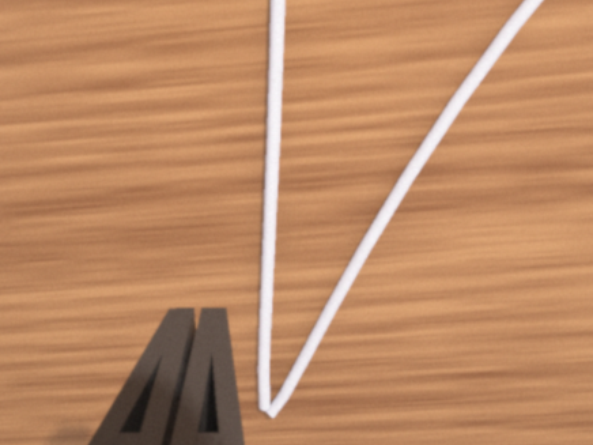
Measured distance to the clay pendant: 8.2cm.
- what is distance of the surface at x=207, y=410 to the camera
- About 8.6cm
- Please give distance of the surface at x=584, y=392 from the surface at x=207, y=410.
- About 16.1cm
